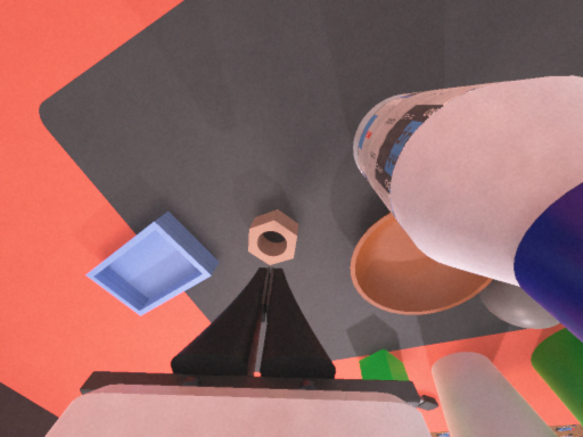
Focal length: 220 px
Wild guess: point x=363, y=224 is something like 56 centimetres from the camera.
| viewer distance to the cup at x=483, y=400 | 17 centimetres |
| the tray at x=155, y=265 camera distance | 19 centimetres |
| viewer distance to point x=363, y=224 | 16 centimetres |
